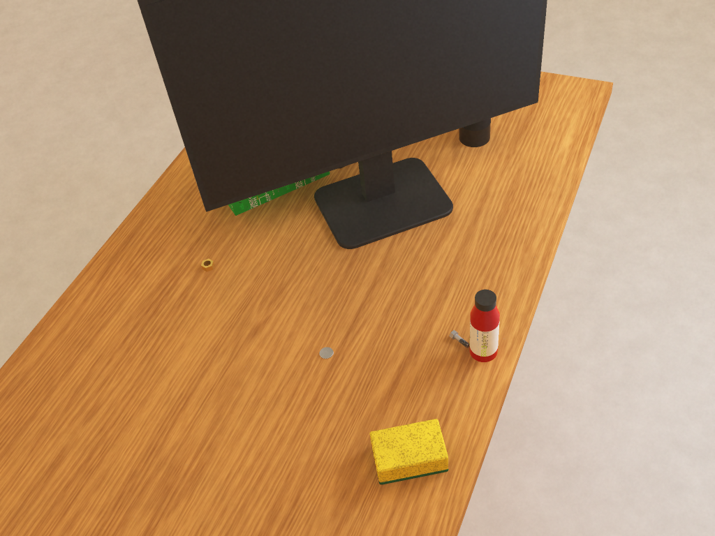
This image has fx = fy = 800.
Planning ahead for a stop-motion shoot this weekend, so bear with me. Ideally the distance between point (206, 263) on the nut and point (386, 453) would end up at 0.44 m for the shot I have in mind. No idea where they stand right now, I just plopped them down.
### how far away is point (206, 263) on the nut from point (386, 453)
0.508 m

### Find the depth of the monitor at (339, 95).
1.253 m

